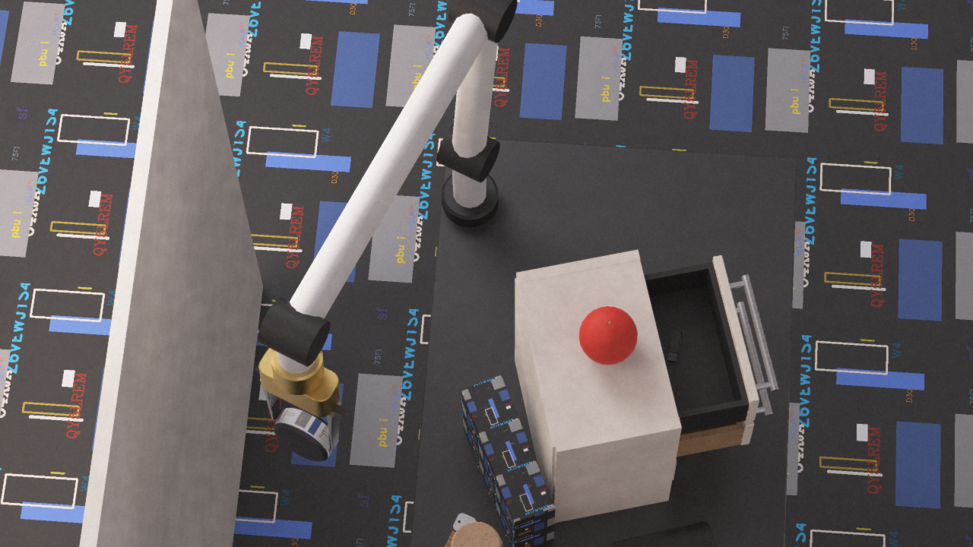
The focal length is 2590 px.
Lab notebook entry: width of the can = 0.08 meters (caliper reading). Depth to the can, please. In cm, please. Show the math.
Real size = 8.0 cm (from the question)
Opposite edges: (277, 420), (329, 446)
Size in the image = √((329 − 277)² + (446 − 420)²) = 58 px
Depth = focal length × real size / size in the image = 2590 × 8.0 / 58 = 357.2 cm
